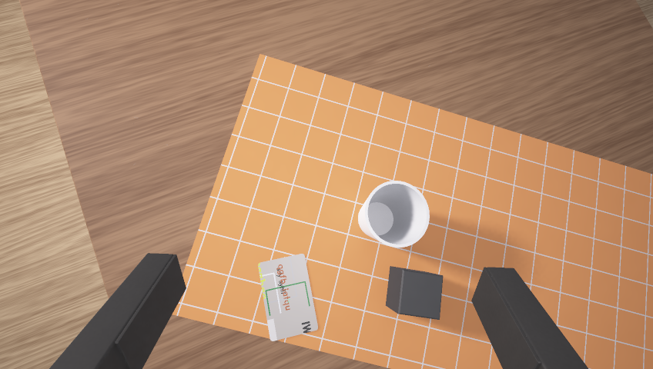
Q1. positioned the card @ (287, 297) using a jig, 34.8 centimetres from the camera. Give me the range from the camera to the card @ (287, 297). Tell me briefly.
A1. 34.8 centimetres, going by the figure you gave.

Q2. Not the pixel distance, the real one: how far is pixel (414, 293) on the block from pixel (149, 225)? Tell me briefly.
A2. Straight line: 30 centimetres.

